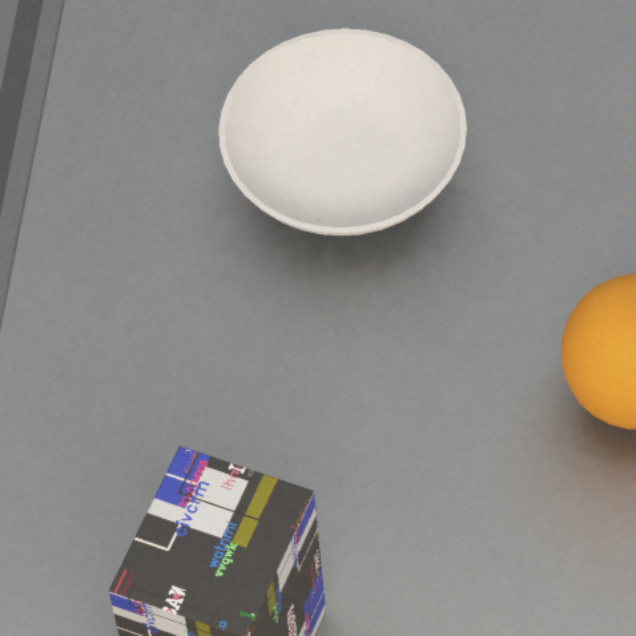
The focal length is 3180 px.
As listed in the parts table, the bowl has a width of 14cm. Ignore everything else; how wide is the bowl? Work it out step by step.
True size ≈ 14.0 cm (from the question)
So the width is 14.0 cm.
